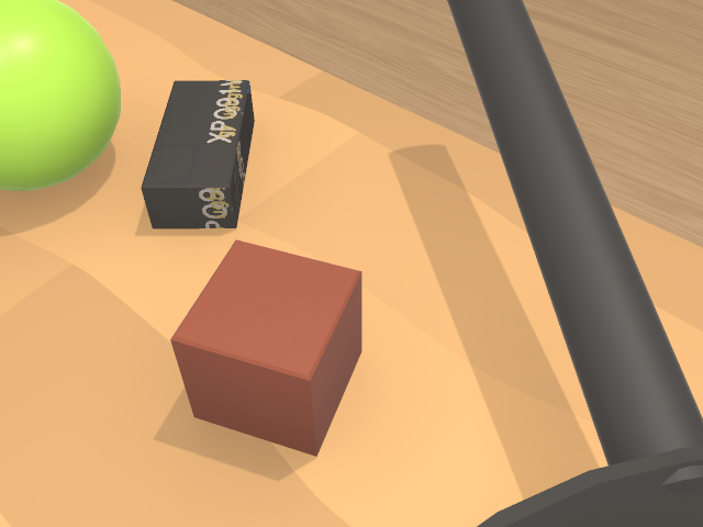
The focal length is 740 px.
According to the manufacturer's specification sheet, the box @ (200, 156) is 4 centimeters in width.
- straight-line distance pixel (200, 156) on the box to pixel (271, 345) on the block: 12 centimeters.
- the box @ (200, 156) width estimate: 4 centimeters.
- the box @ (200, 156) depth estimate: 30 centimeters.
